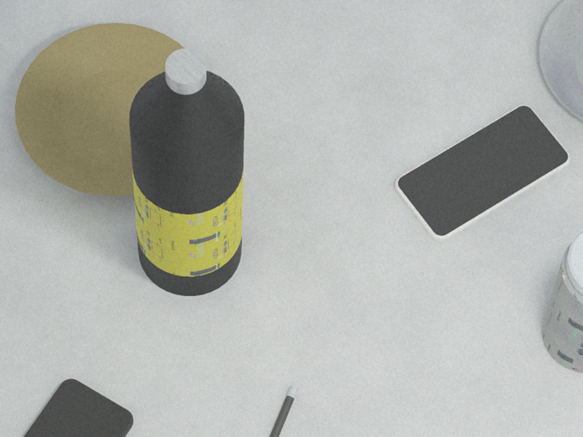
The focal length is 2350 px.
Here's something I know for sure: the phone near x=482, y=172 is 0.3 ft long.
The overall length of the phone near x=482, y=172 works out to 0.3 ft.
